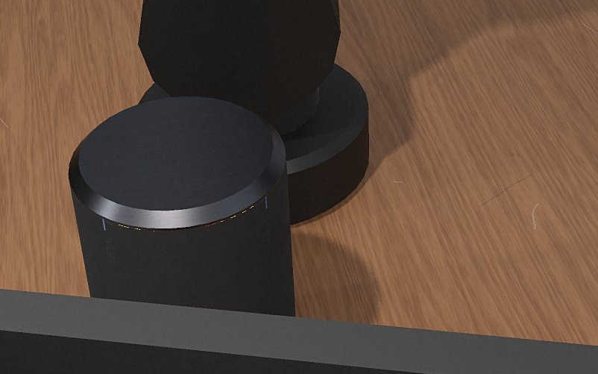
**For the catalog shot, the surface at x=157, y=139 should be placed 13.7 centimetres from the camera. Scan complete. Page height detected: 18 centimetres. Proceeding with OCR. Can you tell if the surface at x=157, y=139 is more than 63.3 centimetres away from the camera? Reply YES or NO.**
NO

